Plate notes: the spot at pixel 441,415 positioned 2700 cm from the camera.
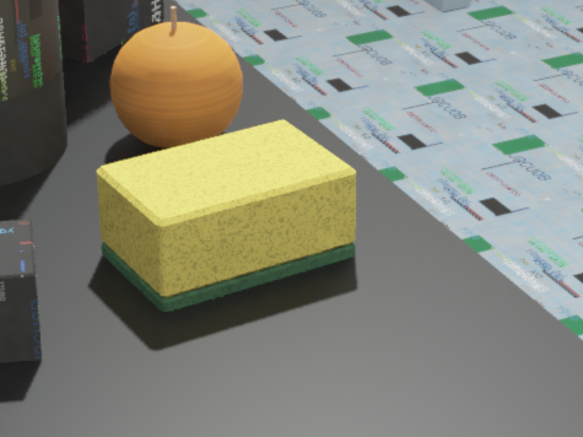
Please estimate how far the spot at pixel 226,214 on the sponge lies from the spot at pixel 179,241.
about 2.1 cm
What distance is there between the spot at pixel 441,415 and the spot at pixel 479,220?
about 194.9 cm
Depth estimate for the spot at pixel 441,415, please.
That 2700 cm doesn't fit this picture. I'd estimate 66.2 cm.
